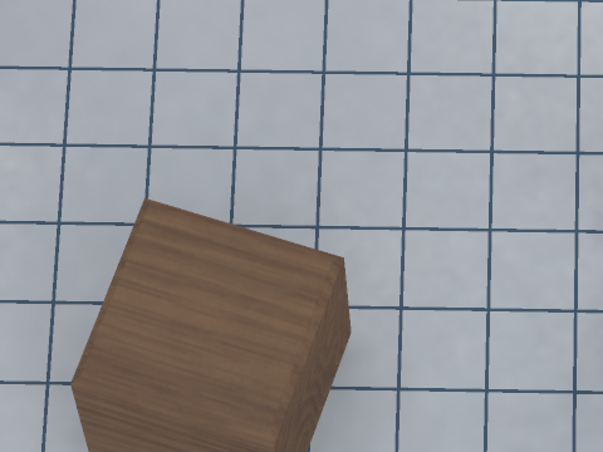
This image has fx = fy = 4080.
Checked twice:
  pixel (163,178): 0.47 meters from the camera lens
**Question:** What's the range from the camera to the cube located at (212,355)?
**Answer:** Approx. 0.436 meters

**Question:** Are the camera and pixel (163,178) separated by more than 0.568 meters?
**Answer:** No

